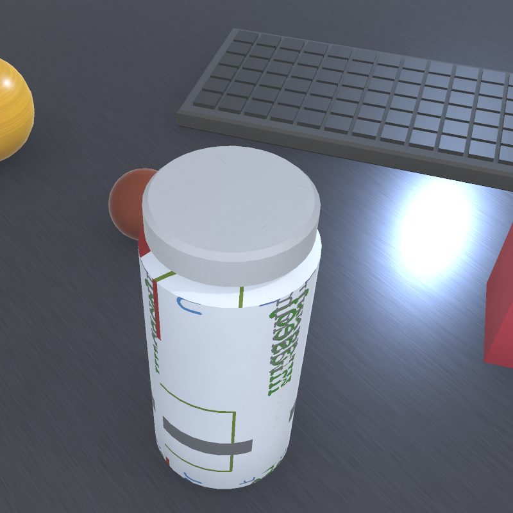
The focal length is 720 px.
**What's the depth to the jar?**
around 0.23 meters

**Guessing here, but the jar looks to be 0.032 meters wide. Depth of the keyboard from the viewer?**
around 0.507 meters

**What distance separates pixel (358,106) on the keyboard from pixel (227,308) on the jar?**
around 0.332 meters

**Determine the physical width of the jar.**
around 0.06 meters

